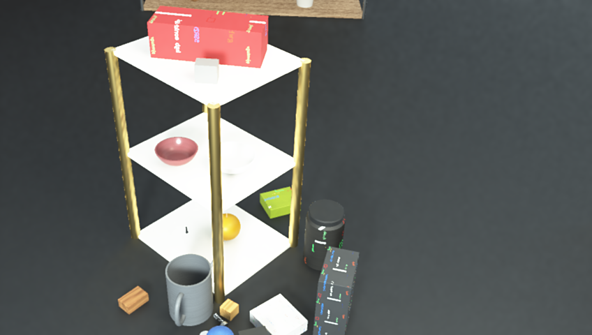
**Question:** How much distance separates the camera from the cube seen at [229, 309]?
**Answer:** around 1237mm

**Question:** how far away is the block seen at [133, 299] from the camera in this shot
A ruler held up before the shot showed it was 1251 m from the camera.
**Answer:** About 1251mm, going by the photo. Is 1251 m a typo?

